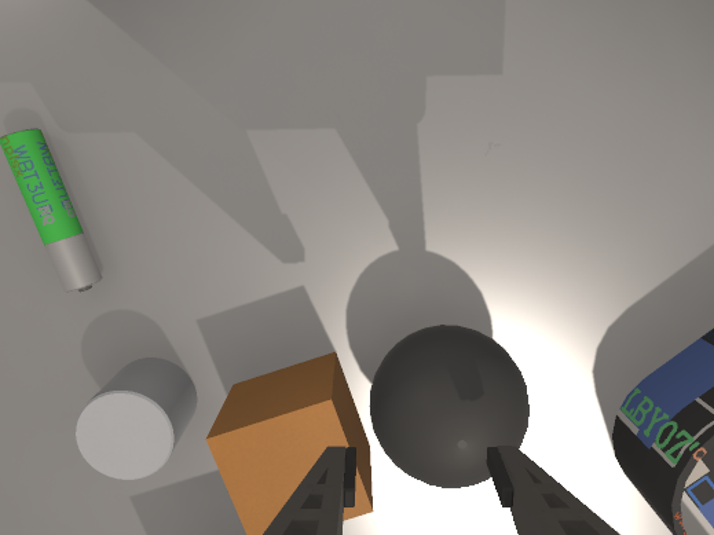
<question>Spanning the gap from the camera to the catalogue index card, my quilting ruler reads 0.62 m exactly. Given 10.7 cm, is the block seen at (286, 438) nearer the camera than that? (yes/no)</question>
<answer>No</answer>
